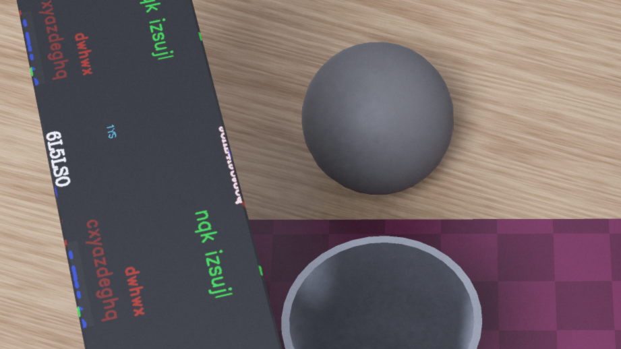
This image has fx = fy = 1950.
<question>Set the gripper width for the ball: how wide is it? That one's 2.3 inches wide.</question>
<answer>2.3 inches.</answer>
